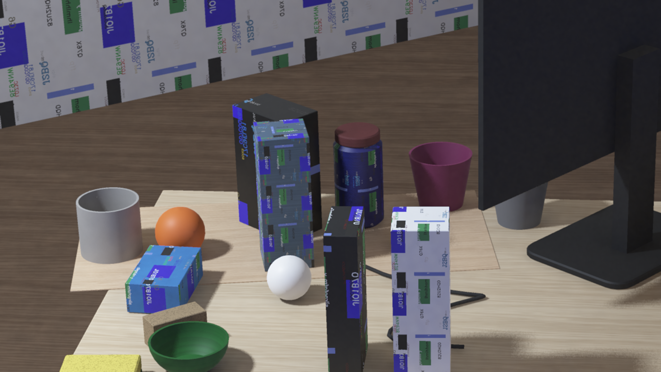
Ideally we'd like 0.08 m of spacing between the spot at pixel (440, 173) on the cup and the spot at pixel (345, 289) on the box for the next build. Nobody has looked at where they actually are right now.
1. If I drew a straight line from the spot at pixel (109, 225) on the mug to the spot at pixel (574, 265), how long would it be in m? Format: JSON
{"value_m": 0.61}
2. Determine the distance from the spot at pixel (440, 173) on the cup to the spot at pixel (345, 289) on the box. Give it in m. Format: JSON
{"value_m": 0.48}
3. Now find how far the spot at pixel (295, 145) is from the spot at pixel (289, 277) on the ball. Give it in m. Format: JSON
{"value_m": 0.17}
